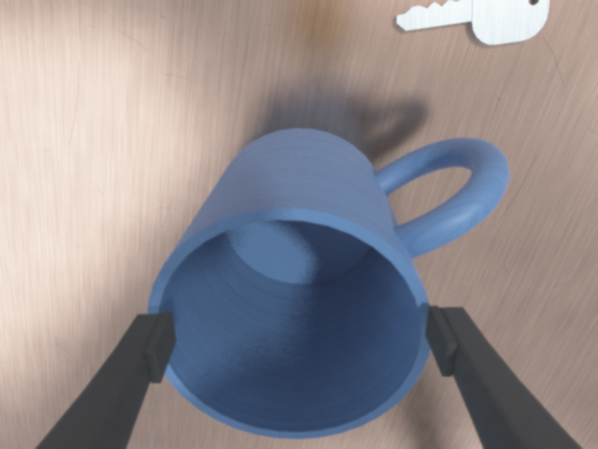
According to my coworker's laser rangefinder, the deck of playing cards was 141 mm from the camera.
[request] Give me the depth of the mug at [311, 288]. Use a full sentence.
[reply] The range from the camera to the mug at [311, 288] is 198 mm.
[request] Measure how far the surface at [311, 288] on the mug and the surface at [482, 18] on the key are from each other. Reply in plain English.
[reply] Straight-line distance, the surface at [311, 288] on the mug to the surface at [482, 18] on the key: 128 mm.
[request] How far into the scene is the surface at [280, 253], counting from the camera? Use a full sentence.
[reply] The camera is separated from the surface at [280, 253] by 197 mm.
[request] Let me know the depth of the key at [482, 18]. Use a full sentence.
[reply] The range from the camera to the key at [482, 18] is 154 mm.
